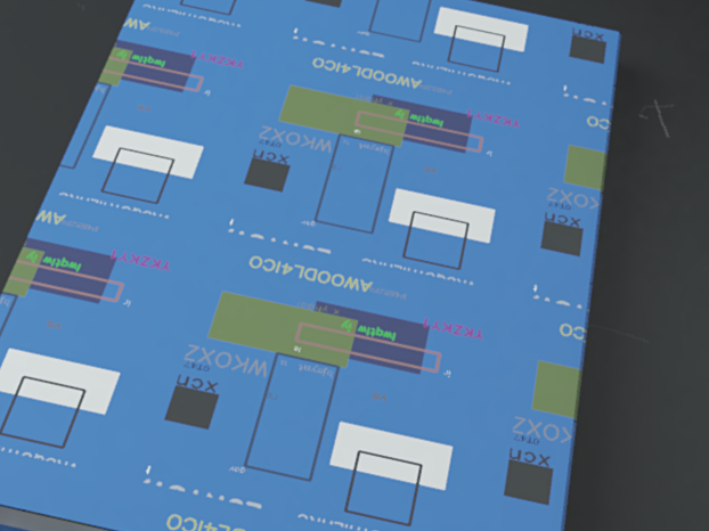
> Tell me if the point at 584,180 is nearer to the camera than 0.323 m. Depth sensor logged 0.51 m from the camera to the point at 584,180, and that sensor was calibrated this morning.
No
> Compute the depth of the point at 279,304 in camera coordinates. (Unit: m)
The depth is 0.461 m.
